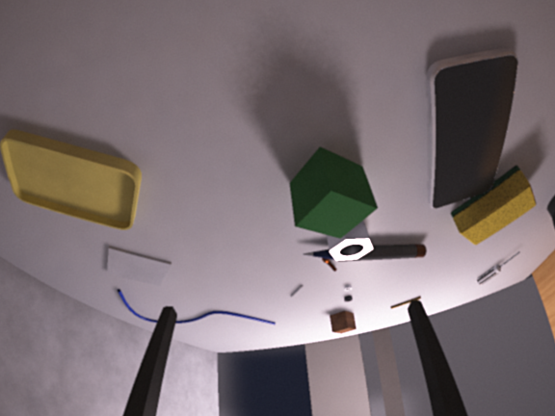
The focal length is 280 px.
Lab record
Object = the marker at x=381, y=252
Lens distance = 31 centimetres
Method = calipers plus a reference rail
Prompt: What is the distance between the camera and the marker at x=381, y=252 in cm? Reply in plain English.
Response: It's 31 centimetres.

